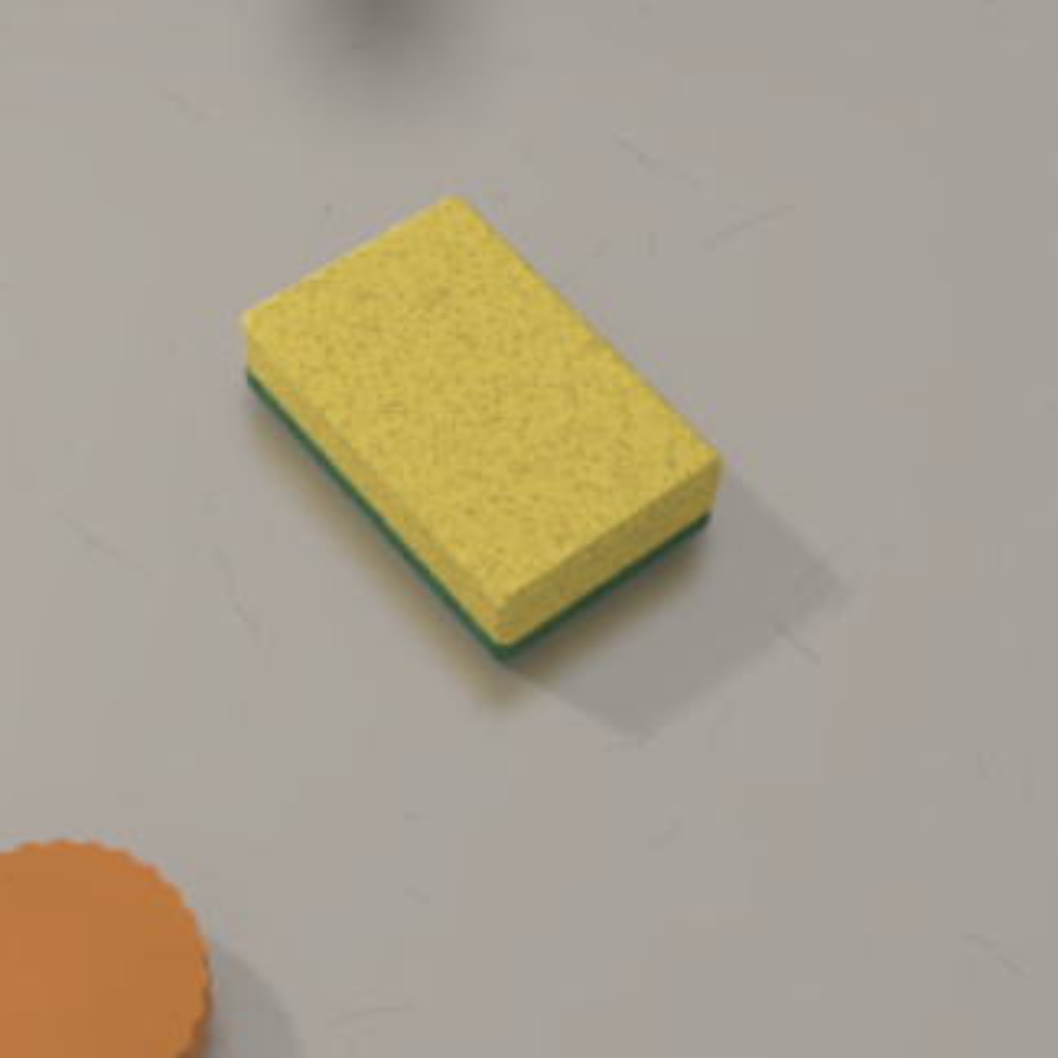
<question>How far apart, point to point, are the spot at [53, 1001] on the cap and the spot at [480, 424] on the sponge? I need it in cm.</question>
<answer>roughly 14.7 cm</answer>
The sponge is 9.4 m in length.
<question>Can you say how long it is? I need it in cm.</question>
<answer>9.4 m can't be right. It looks like about 9.4 cm.</answer>
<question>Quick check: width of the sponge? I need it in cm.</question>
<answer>roughly 6.4 cm</answer>
